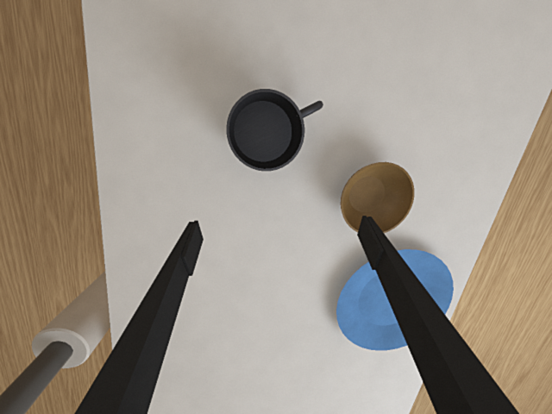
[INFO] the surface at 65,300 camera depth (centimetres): 116.5
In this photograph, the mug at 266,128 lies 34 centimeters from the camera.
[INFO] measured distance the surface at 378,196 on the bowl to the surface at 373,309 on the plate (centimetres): 23.7
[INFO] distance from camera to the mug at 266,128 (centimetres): 34
